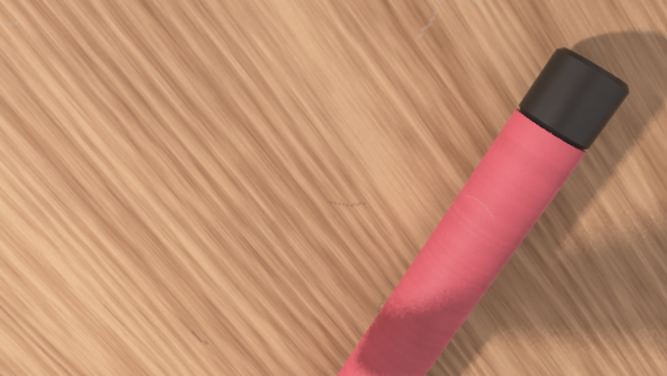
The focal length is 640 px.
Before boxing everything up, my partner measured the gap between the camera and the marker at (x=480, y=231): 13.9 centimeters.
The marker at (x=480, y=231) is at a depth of 13.9 centimeters.
